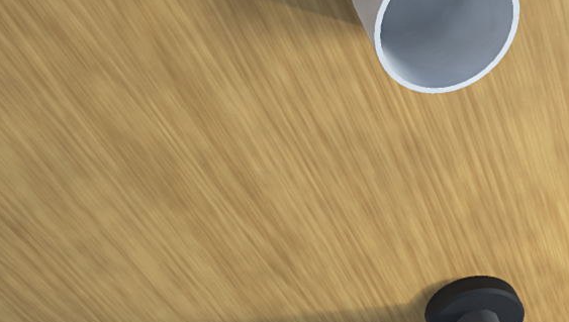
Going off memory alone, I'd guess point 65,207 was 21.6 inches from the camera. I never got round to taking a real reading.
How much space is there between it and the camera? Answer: ~19 inches.
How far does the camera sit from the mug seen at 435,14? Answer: ~16.1 inches.
